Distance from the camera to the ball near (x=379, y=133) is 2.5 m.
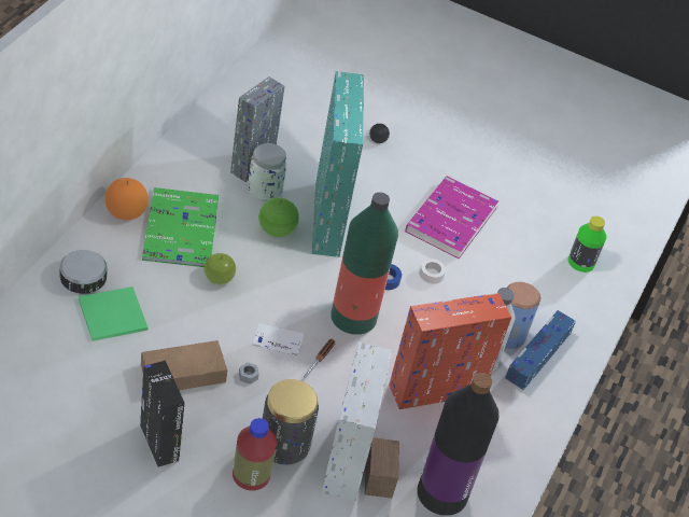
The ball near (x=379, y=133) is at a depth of 2.5 m.
